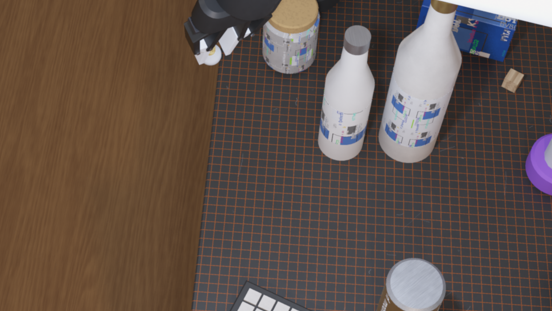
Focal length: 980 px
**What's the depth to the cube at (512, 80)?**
about 134.4 cm

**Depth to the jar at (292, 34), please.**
about 128.6 cm

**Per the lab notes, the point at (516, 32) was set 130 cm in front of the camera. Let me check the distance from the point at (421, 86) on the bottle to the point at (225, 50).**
about 21.5 cm

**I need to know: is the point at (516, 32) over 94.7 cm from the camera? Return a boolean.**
true

